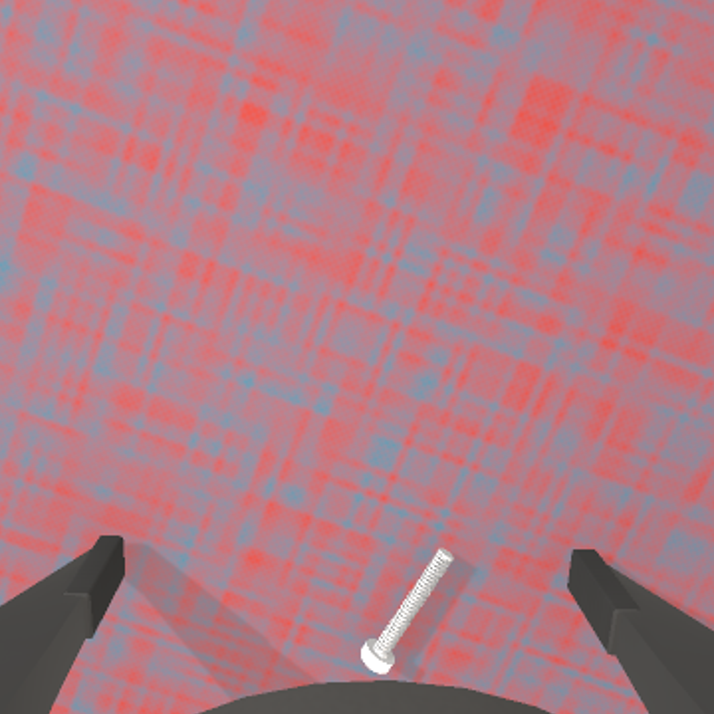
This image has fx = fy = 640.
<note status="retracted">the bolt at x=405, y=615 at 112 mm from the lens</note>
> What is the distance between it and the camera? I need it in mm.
The camera is 147 mm from the bolt at x=405, y=615.
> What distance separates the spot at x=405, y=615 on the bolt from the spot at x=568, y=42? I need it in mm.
Close to 125 mm.
